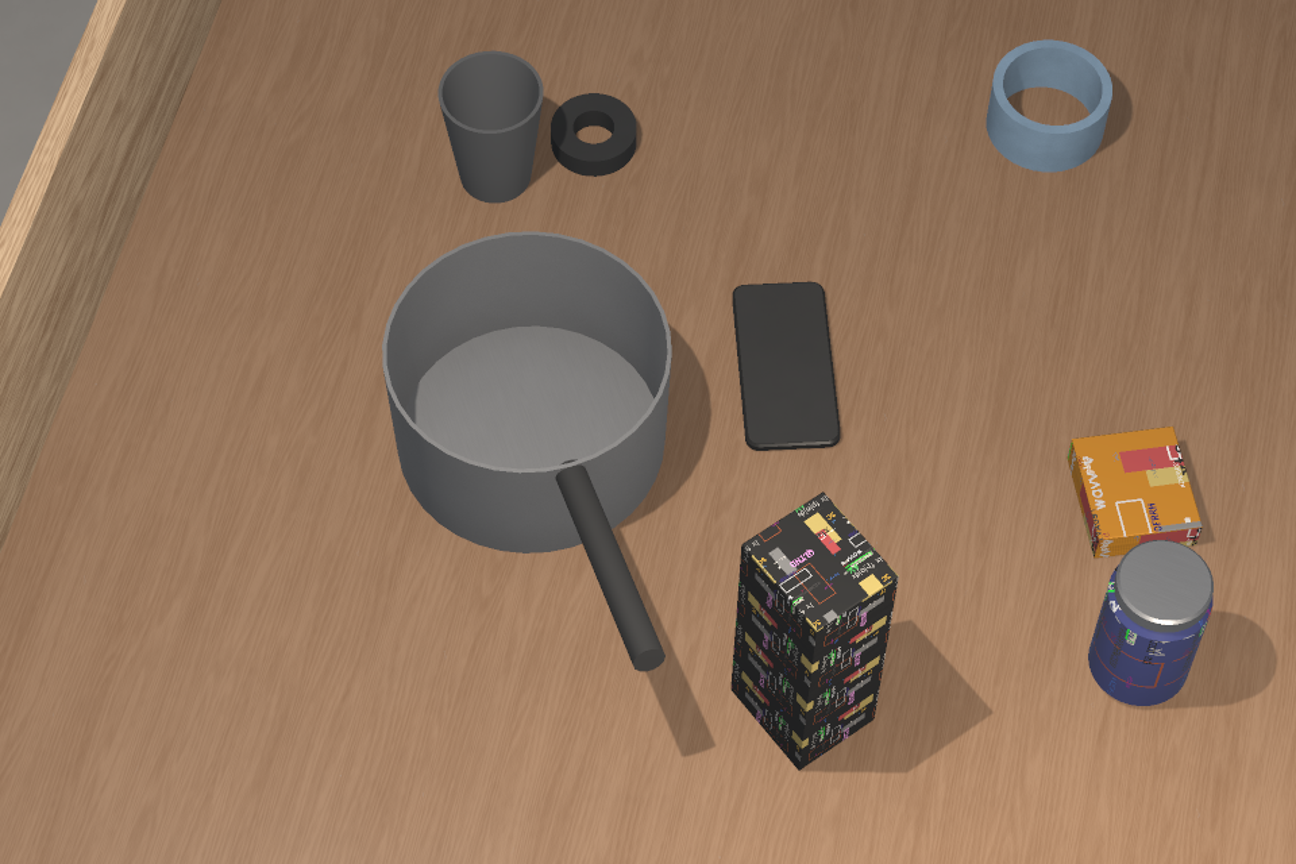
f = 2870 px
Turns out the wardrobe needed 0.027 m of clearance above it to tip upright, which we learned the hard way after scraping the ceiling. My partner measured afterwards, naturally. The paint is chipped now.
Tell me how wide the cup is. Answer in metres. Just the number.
0.07
